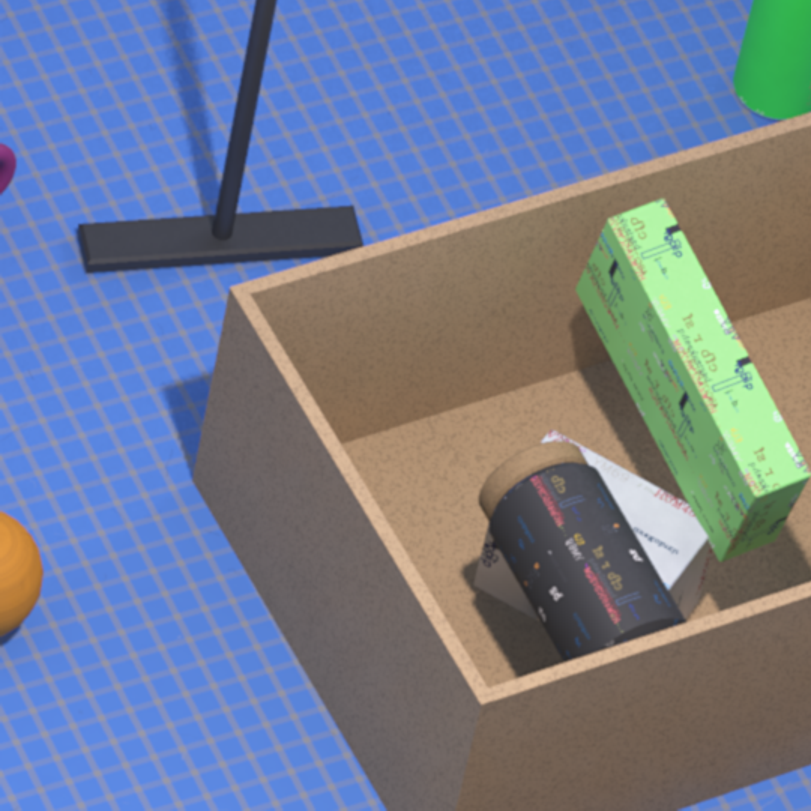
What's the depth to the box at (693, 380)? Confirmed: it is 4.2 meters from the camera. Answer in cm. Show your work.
Distance = 420.0 cm (from the question)
No estimate is needed, so the answer is 420.0 cm.
